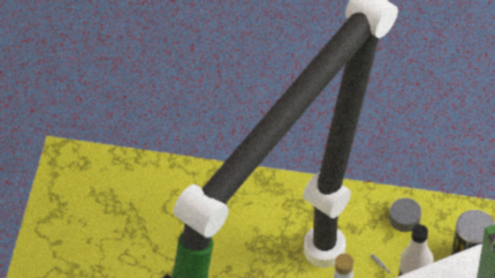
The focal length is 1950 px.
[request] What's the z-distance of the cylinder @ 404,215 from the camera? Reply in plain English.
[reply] Relative to the camera, the cylinder @ 404,215 sits at a depth of 3.72 m.
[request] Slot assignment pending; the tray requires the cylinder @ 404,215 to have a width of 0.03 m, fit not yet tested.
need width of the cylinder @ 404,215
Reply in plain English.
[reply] The cylinder @ 404,215 has a width of 0.06 m.
